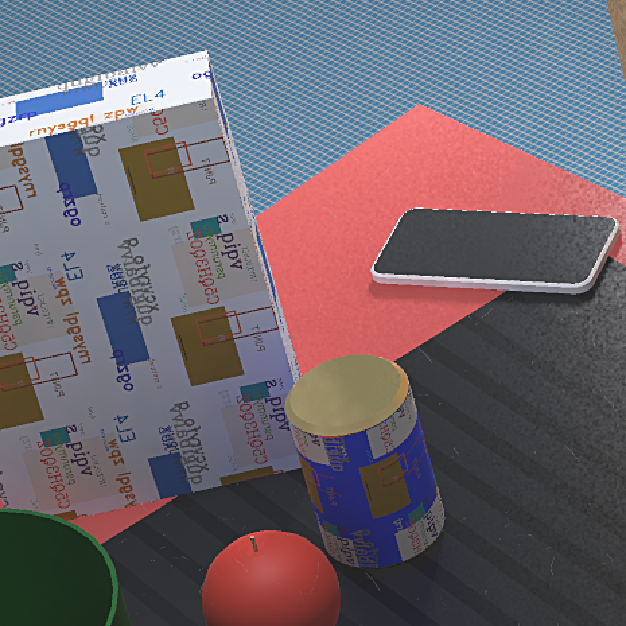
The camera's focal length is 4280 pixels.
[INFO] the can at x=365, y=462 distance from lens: 2.47m.
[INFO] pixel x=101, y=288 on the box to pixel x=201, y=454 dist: 0.14m.
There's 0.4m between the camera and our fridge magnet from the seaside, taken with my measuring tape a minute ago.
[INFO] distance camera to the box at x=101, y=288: 2.53m.
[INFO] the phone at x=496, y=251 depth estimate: 2.74m.
